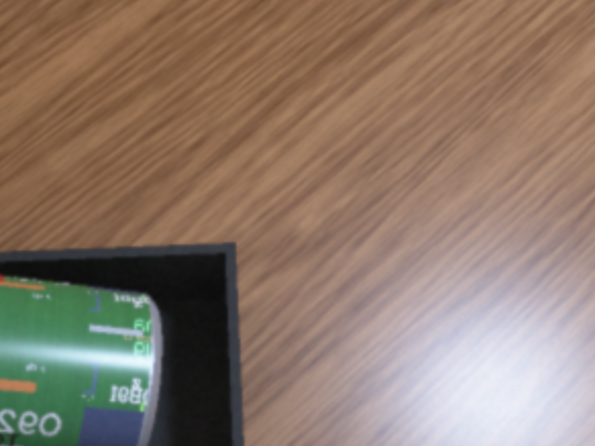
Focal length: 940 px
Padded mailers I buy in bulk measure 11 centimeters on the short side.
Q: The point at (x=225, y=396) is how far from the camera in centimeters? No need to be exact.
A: 47 centimeters, roughly.
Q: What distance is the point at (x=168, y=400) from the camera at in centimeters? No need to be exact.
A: It's 47 centimeters away.
